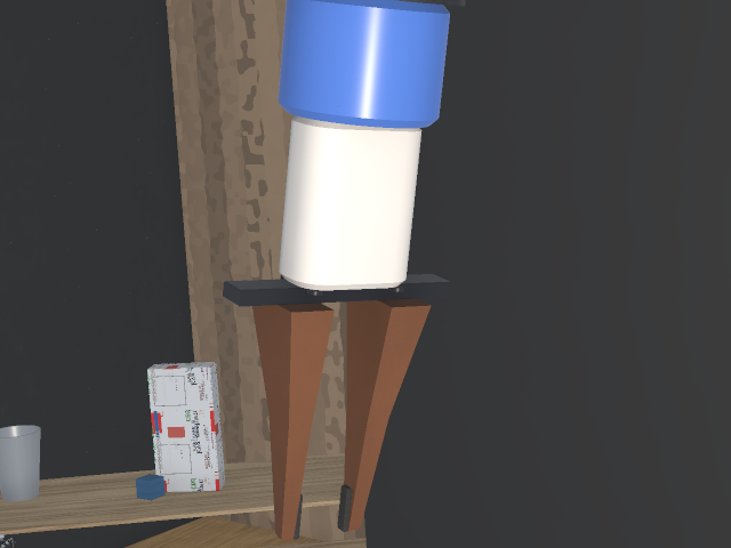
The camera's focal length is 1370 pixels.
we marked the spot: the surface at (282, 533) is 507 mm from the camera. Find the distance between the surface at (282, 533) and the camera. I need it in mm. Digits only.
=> 507
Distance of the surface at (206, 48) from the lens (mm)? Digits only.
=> 3907
